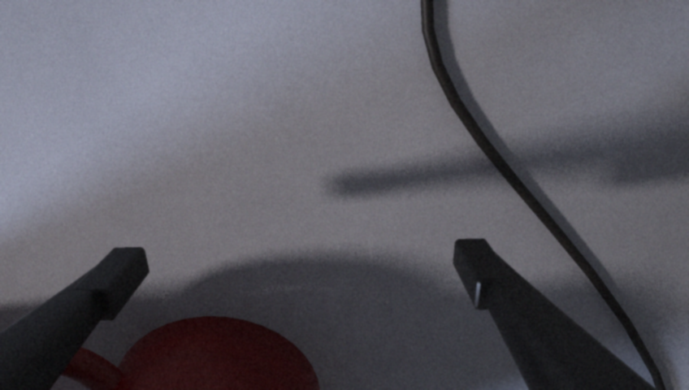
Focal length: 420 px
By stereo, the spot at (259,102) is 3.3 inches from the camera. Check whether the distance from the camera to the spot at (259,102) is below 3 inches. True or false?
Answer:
False
